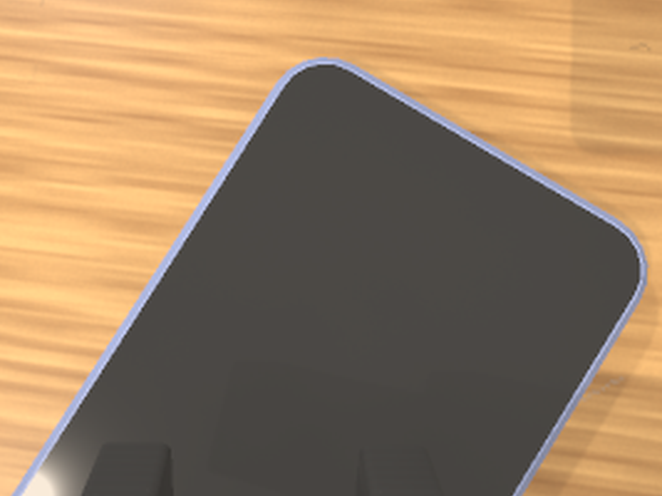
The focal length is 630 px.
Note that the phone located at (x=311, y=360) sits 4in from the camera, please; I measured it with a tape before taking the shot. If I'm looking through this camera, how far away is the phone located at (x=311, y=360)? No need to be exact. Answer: 4in
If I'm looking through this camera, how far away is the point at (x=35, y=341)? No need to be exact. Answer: 4in
